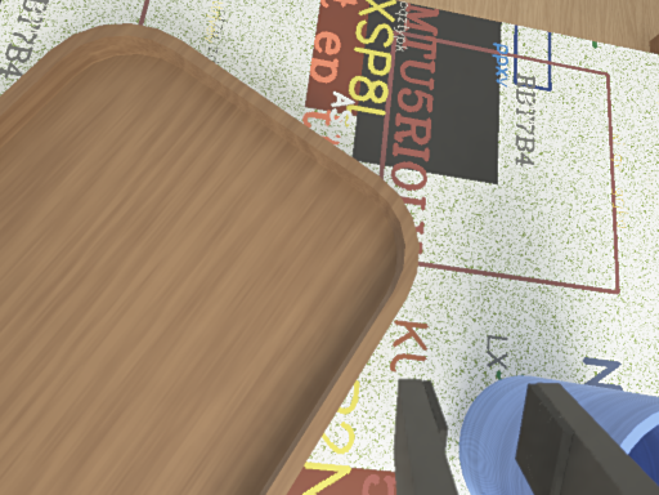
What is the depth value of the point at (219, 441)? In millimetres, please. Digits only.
173

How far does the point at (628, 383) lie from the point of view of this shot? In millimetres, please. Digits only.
205

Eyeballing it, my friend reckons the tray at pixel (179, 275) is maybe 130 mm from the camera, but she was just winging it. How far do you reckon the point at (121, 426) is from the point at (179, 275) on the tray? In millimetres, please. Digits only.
68

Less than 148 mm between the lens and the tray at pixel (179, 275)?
Nope

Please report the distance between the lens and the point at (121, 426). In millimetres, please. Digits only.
170

